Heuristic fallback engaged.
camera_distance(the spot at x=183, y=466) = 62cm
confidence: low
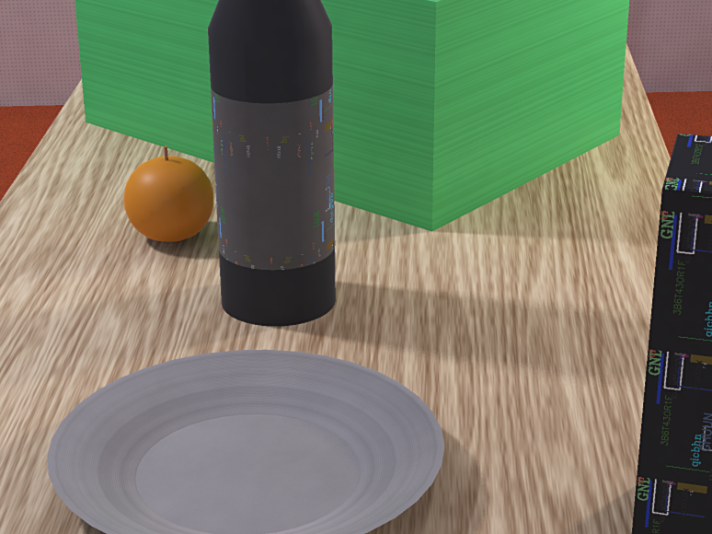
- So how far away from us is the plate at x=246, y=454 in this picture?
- approximately 83.7cm
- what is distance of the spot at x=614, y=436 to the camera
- approximately 86cm
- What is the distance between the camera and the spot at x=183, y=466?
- approximately 82.7cm
